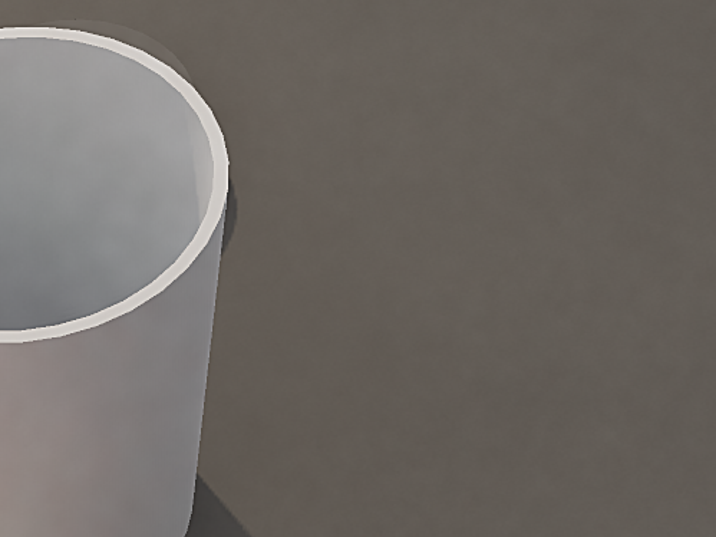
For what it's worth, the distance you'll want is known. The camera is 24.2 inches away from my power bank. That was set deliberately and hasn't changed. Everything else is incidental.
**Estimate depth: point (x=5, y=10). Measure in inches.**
39.2 inches.

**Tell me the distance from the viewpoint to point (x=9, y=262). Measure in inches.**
34.6 inches.

